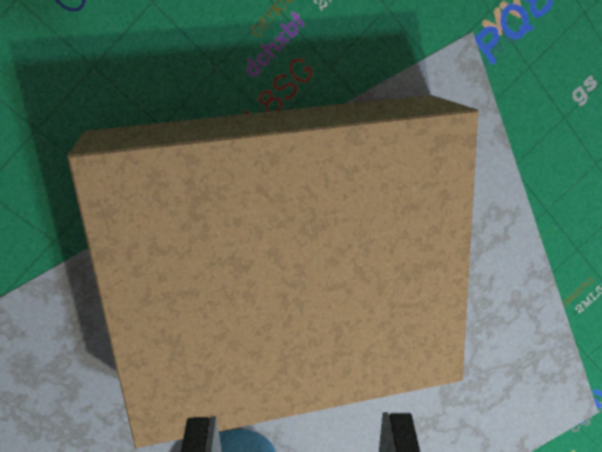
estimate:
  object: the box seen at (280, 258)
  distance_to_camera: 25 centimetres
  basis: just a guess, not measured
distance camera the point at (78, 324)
Maybe 25.3 centimetres.
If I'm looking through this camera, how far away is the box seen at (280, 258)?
The camera is 21.6 centimetres from the box seen at (280, 258).
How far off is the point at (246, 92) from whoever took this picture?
Looks like 23.3 centimetres.
